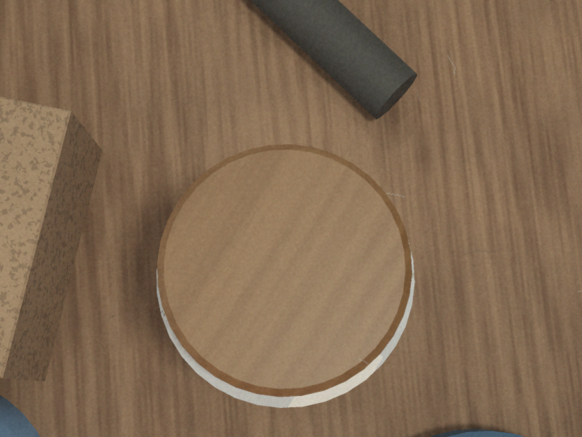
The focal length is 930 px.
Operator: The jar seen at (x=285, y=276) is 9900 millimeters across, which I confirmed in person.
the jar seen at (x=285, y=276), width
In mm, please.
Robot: That 9900 millimeters doesn't fit this picture. I'd estimate 65 millimeters.
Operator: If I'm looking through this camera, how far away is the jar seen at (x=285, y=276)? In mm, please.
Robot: 235 millimeters
